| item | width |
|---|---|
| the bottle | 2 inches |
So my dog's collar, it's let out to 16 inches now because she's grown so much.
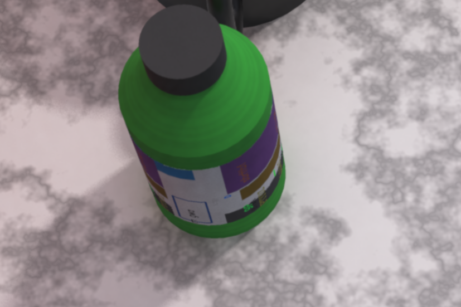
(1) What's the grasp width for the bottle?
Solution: 2 inches.
